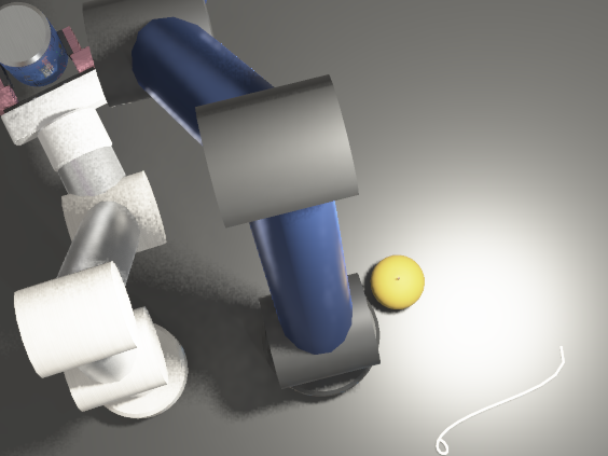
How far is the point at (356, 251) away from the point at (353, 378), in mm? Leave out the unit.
148

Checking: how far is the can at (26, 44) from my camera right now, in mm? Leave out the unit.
1383

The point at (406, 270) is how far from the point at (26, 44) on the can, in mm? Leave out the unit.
463

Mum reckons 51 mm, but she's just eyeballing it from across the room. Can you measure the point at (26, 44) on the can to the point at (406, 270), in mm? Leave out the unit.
463

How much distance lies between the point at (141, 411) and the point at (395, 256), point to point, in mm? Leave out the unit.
320

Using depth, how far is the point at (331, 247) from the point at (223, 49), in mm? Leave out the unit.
194

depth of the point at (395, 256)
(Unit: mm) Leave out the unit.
1510

